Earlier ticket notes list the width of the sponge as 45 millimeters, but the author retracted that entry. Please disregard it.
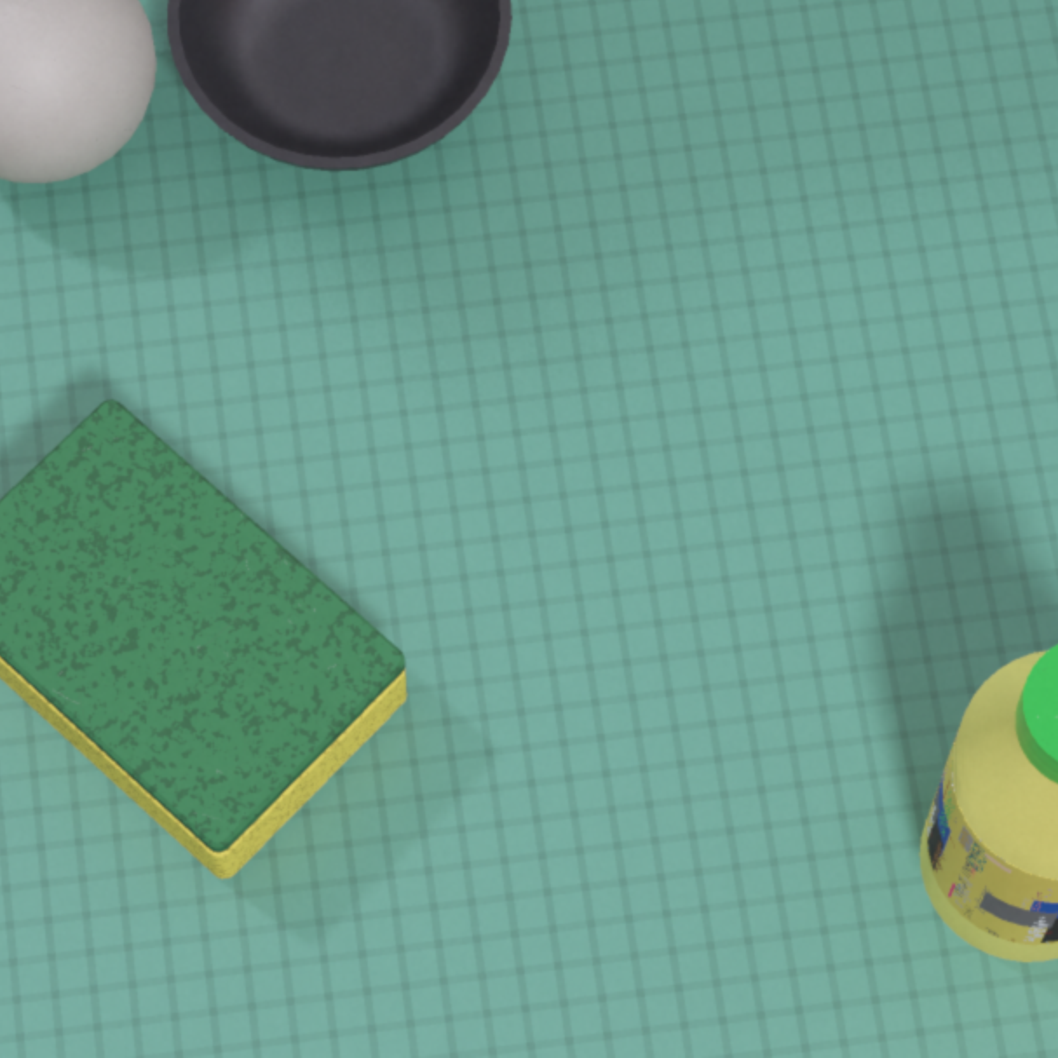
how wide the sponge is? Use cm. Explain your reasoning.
Depth ≈ 92.5 cm
Opposite edges: (69, 739), (263, 529)
Size in the image = √((263 - 69)² + (739 - 529)²) = 286 px
Focal length ≈ 3930 px
True size = depth × size in the image / focal length = 92.5 × 286 / 3930 = 6.7 cm
